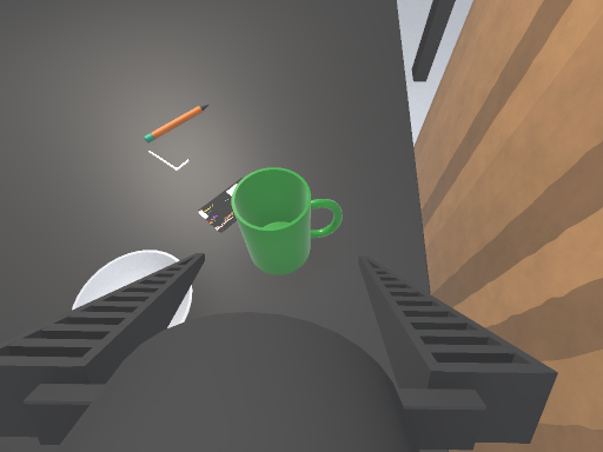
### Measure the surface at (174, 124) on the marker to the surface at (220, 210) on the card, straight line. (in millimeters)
Approximately 205 mm.

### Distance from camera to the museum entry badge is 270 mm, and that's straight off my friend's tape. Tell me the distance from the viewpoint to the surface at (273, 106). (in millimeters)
Approximately 532 mm.

